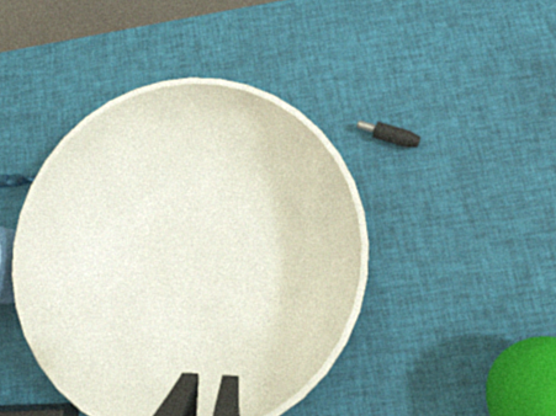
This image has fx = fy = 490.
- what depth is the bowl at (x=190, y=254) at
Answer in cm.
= 29
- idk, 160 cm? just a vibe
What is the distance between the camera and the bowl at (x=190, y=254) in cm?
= 29
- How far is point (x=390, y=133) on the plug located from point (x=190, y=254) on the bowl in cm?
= 13.7
